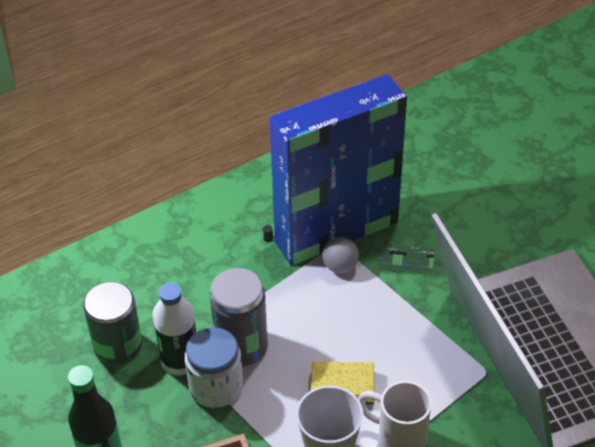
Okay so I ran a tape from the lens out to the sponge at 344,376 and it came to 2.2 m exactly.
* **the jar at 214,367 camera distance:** 2.1 m
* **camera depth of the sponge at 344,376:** 2.2 m
